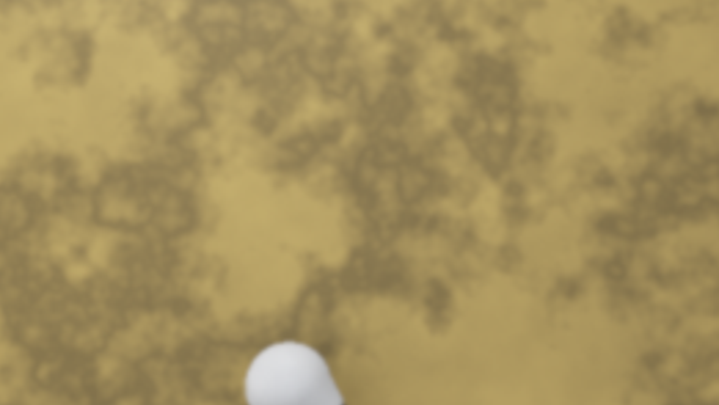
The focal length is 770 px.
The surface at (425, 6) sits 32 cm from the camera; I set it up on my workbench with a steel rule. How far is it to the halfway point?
It works out to 16 cm.
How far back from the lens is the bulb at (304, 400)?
The bulb at (304, 400) sits 27.7 cm from the camera.
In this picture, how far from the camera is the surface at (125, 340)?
The distance between the lens and the surface at (125, 340) is 31.1 cm.
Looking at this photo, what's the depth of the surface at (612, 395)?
Along the camera's viewing axis, the surface at (612, 395) is 30.4 cm out.
